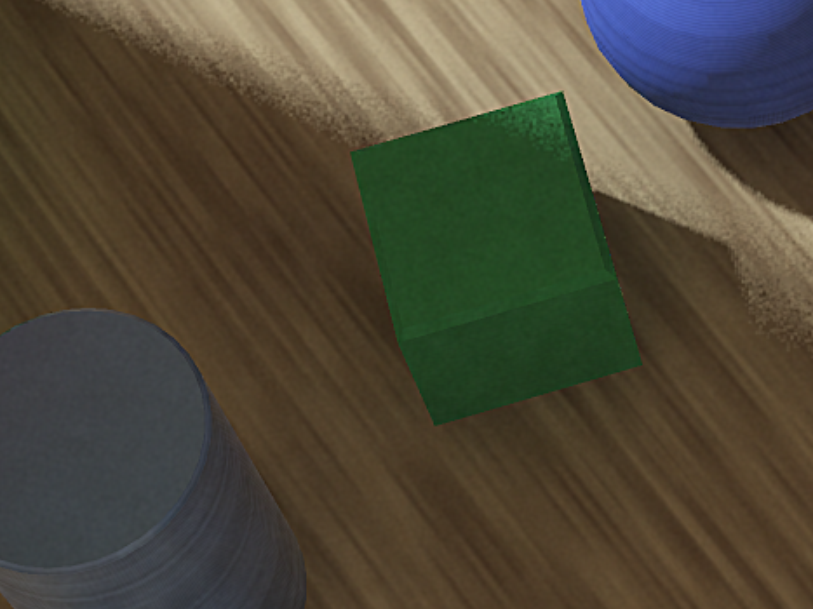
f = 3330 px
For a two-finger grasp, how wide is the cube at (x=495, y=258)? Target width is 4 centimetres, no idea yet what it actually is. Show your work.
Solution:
Distance ≈ 38.9 cm
Edges: (384, 291), (602, 228)
Size in pixels = √((602 − 384)² + (291 − 228)²) = 227 px
True size = distance × size in pixels ÷ focal length = 38.9 × 227 ÷ 3330 = 2.7 cm
